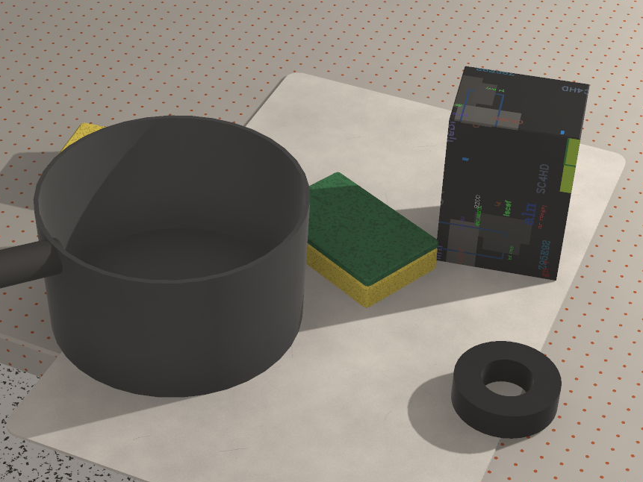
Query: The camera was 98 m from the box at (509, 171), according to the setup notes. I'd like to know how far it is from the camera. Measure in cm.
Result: That 98 m doesn't fit this picture. I'd estimate 97.7 cm.
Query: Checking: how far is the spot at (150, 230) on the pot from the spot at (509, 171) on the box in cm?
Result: 25.3 cm
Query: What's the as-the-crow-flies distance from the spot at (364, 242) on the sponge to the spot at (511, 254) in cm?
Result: 10 cm
